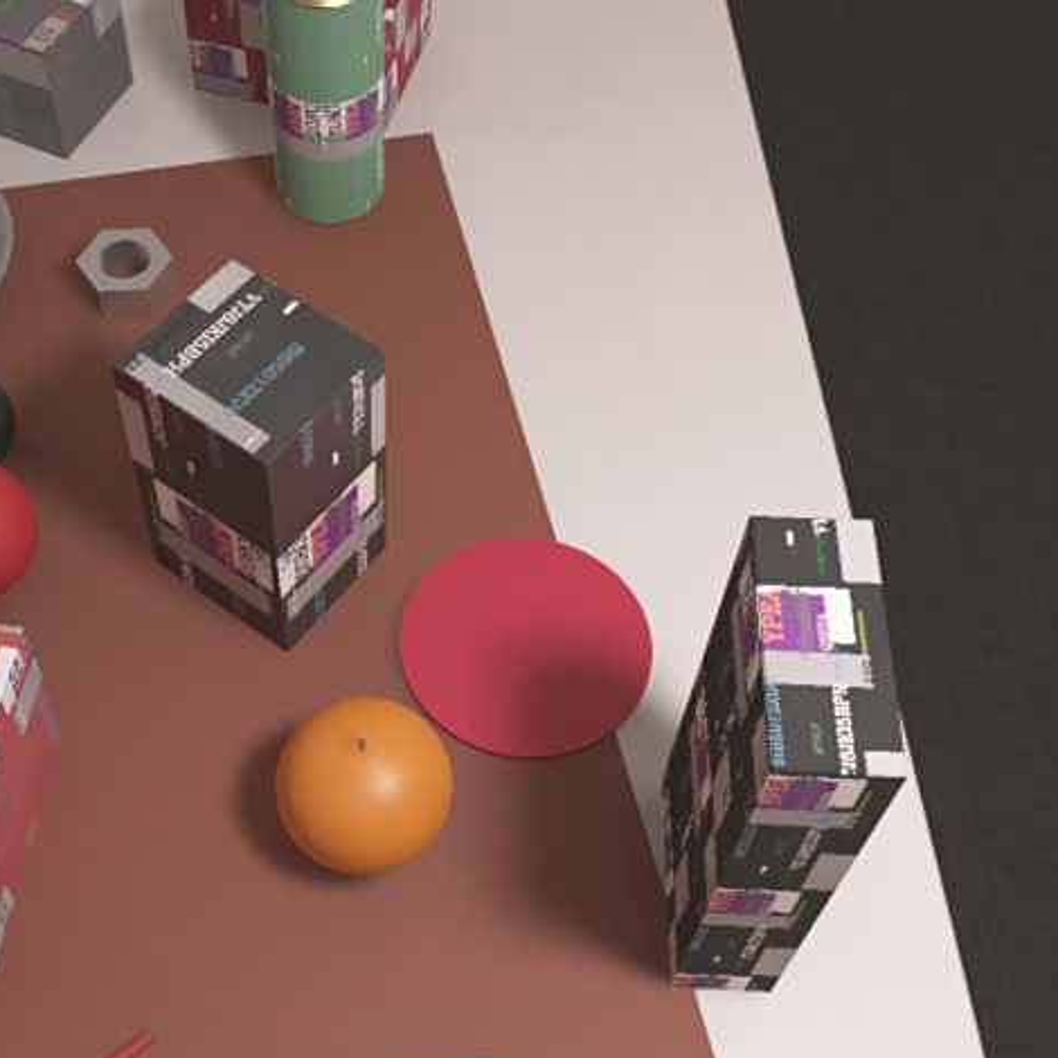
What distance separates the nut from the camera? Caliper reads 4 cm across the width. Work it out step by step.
True size = 4.0 cm (from the question)
Endpoints: (80, 276), (174, 272)
Apparent size = √((174 - 80)² + (276 - 272)²) = 94 px
Focal length ≈ 1570 px
Depth = focal length × true size / apparent size = 1570 × 4.0 / 94 = 66.8 cm
